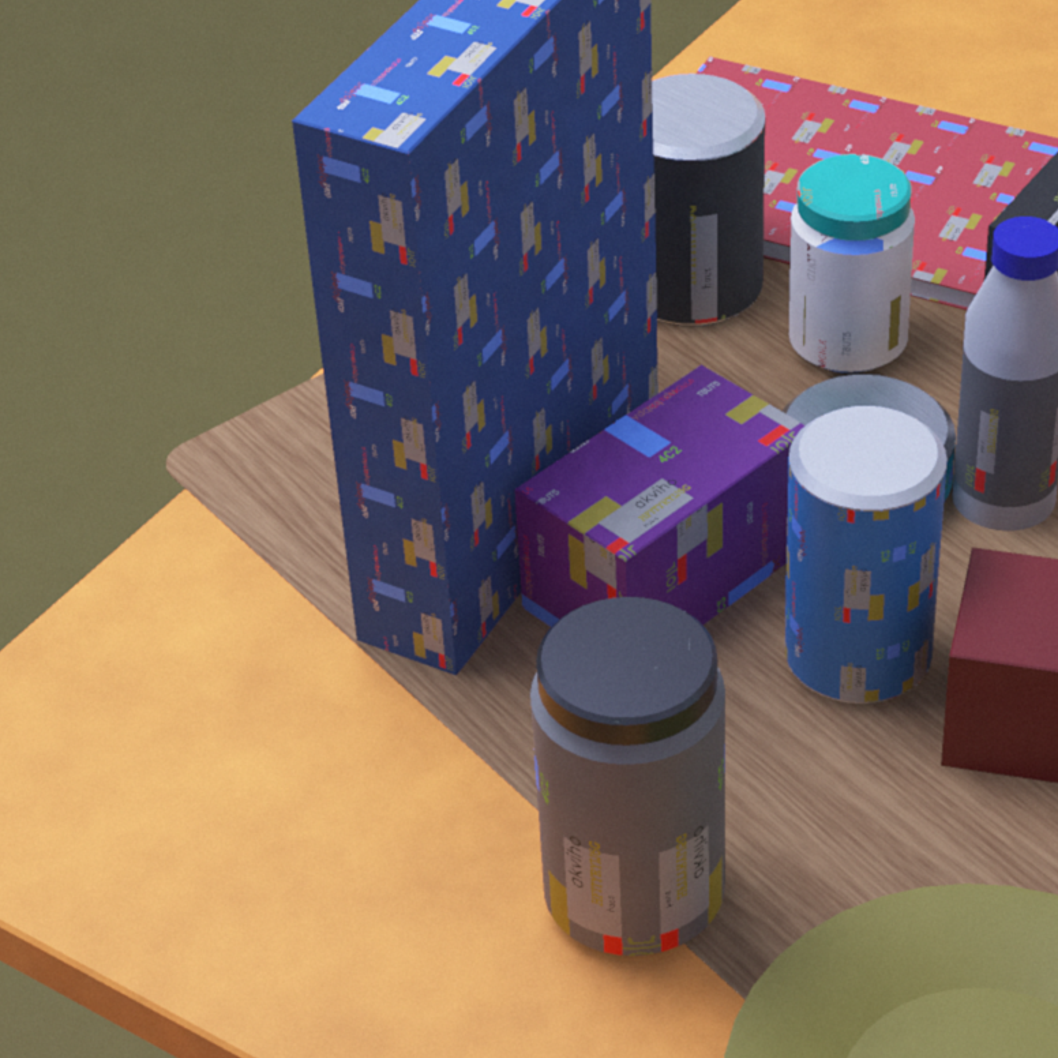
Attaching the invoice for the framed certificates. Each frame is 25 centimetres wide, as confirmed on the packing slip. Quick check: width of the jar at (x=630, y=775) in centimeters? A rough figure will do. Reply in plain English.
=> Something like 7 centimetres.
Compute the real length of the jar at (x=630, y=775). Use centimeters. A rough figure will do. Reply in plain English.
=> Approximately 15 centimetres.
